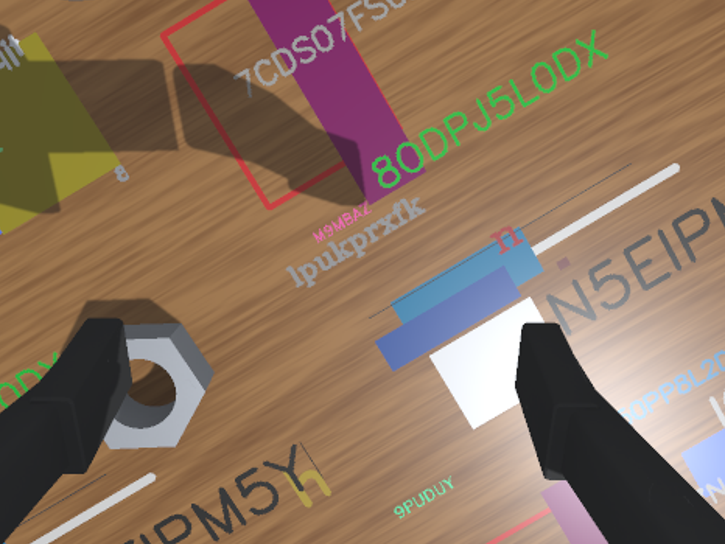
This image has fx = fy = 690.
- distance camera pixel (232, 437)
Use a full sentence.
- Relative to the camera, pixel (232, 437) sits at a depth of 26.3 centimeters.
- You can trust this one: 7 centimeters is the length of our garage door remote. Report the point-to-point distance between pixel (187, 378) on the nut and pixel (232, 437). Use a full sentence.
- A straight line from pixel (187, 378) on the nut to pixel (232, 437) would be 3.8 centimeters long.
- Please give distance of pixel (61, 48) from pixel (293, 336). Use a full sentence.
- In the real scene, pixel (61, 48) and pixel (293, 336) are separated by 13 centimeters, point to point.
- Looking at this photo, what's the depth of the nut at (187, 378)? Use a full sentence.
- The nut at (187, 378) is at a depth of 23.7 centimeters.
